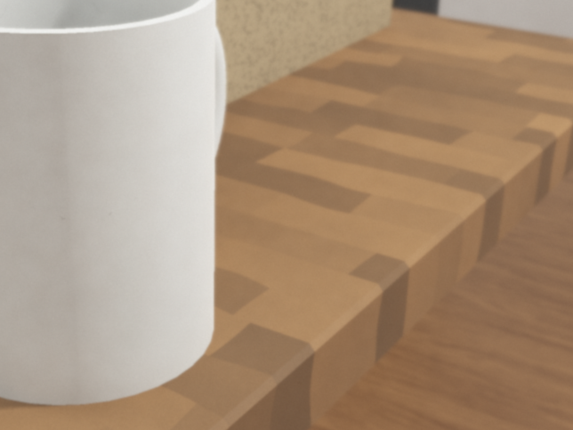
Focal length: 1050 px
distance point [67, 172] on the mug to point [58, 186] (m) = 0.004
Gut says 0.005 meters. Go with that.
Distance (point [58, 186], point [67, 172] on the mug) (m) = 0.004
